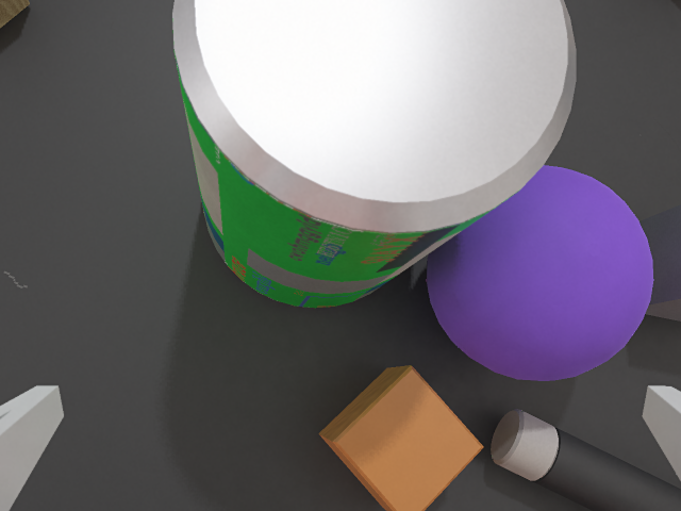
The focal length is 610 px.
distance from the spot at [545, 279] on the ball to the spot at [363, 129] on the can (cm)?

Approx. 7.6 centimeters.

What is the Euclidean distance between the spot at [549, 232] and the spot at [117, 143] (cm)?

Approx. 14.1 centimeters.

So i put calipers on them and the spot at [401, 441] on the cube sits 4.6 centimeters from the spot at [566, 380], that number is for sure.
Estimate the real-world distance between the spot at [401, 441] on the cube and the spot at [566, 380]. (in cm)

4.6 centimeters.

